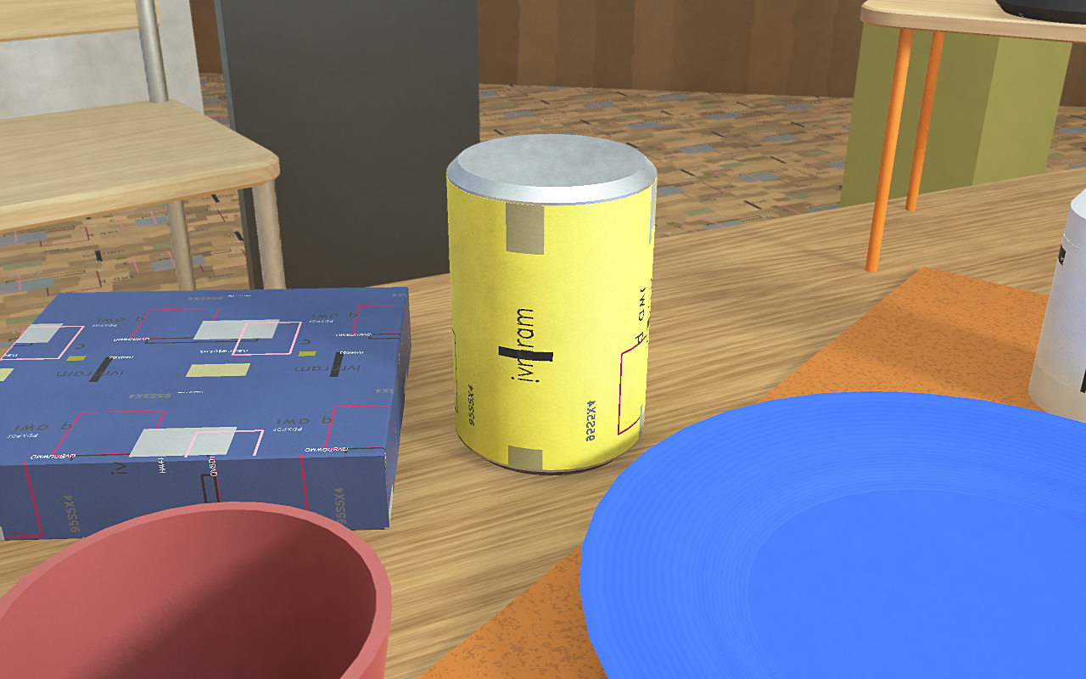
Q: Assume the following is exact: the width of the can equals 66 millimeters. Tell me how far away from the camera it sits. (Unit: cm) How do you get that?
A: True size ≈ 6.6 cm, as given
Edge pixels: (451, 304), (650, 304)
Size in the image = 650 - 451 = 199 px
Focal length ≈ 1070 px
Depth = focal length · true size / size in the image = 1070 · 6.6 / 199 = 35.5 cm
